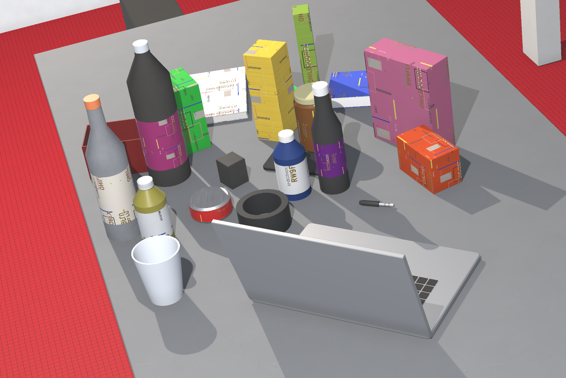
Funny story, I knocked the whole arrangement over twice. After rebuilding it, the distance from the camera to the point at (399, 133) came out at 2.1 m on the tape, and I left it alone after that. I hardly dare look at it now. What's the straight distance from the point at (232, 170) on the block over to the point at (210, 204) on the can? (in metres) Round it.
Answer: 0.1 m
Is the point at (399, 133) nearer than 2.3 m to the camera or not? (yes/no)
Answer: yes
